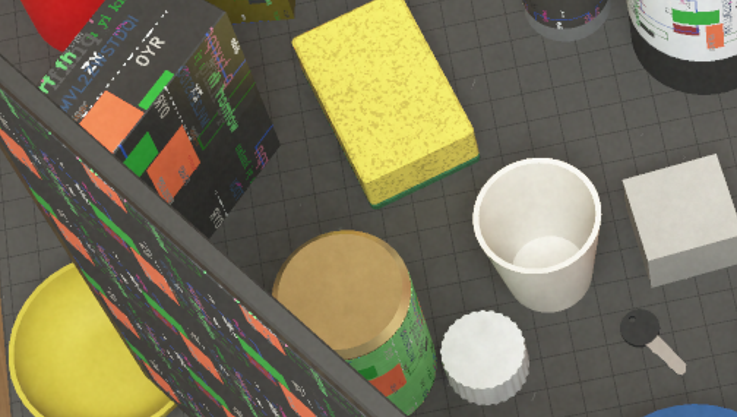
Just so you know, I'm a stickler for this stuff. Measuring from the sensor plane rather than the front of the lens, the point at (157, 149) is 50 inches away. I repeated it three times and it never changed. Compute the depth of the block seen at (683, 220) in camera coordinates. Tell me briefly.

The camera is 51 inches from the block seen at (683, 220).

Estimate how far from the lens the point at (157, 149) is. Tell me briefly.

50 inches from the camera.

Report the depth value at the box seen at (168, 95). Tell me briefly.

The depth is 49 inches.

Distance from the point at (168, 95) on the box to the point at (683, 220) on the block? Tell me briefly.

Straight line: 11 inches.

